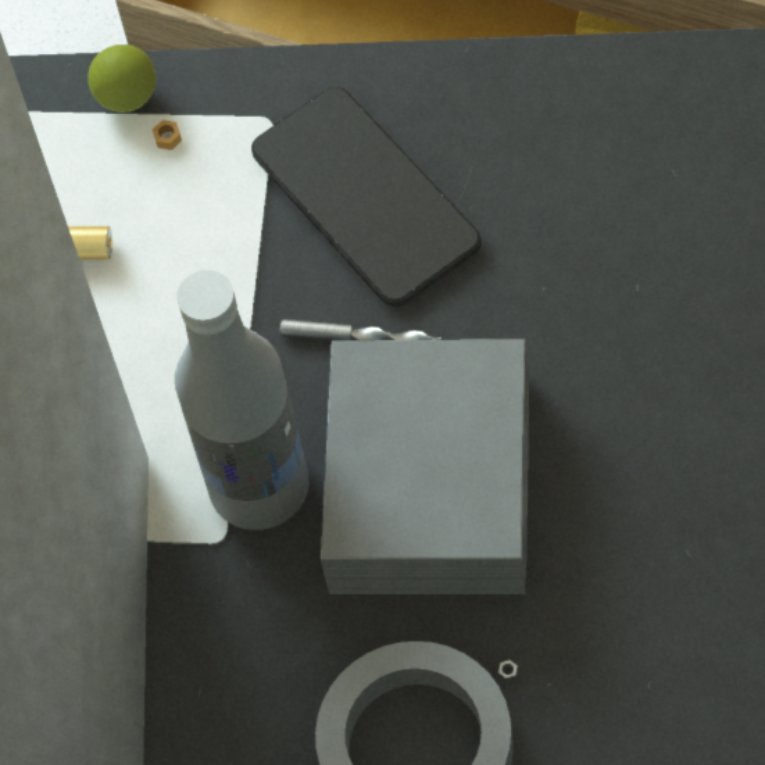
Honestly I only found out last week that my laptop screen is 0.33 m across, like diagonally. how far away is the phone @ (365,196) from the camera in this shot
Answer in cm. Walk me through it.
Real size ≈ 7.3 cm
Edges: (322, 234), (407, 157)
Apparent size = sqrt((407 - 322)^2 + (234 - 157)^2) = 115 px
Focal length ≈ 3130 px
Depth = focal length * real size / apparent size = 3130 * 7.3 / 115 = 198.7 cm
